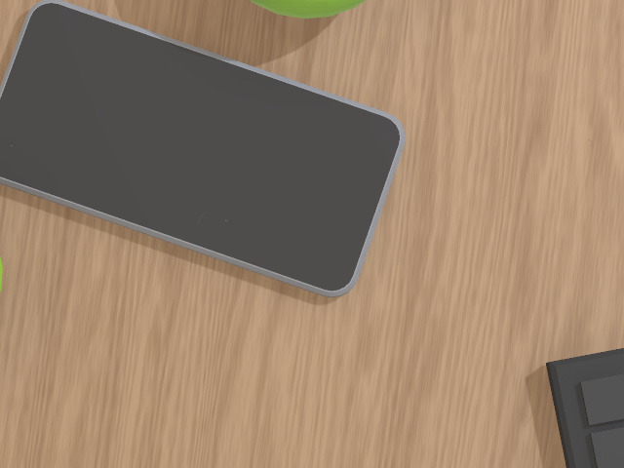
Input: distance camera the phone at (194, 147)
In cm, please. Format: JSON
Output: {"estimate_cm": 80.4}
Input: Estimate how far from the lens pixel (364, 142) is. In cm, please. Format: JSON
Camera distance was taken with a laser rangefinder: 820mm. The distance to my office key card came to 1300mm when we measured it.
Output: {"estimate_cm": 82}
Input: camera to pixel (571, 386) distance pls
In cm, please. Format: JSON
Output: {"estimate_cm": 80.5}
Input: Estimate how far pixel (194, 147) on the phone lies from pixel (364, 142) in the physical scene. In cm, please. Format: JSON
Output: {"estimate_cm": 6.5}
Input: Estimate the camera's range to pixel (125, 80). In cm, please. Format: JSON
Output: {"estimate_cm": 82.2}
